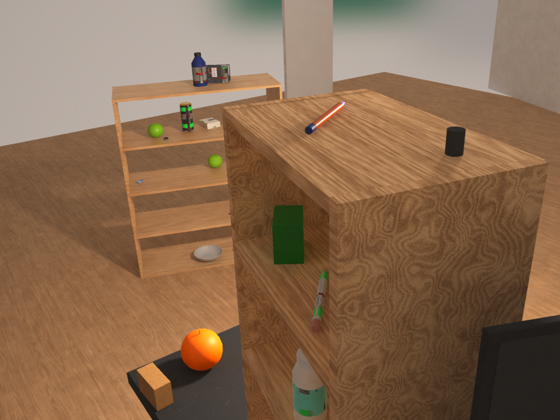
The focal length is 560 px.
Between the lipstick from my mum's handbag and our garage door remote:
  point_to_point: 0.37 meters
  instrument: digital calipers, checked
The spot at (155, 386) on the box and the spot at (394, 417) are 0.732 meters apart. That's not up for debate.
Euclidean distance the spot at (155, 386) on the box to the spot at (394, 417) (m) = 0.732
